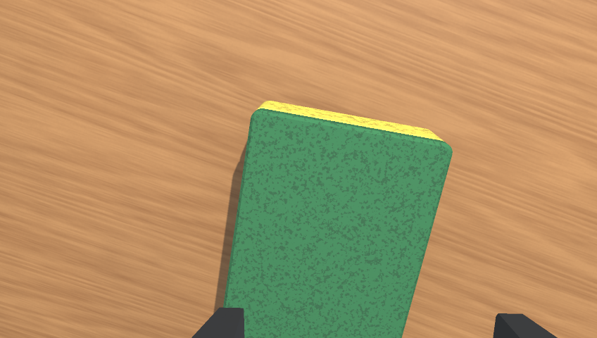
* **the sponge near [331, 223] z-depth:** 148 mm
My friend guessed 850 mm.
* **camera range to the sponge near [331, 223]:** 148 mm
